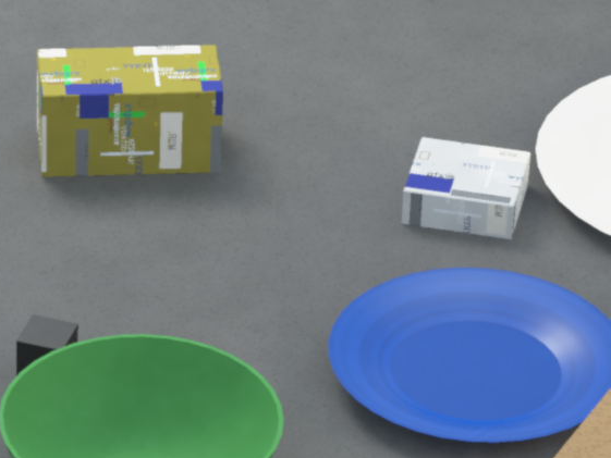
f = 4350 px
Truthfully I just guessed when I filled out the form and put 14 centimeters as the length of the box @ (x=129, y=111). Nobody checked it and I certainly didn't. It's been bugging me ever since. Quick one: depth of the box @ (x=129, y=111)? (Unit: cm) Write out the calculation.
True size ≈ 13.3 cm
Edge pixels: (37, 113), (223, 108)
Apparent size = √((223 − 37)² + (113 − 108)²) = 186 px
Depth = focal length × true size / apparent size = 4350 × 13.3 / 186 = 311.0 cm
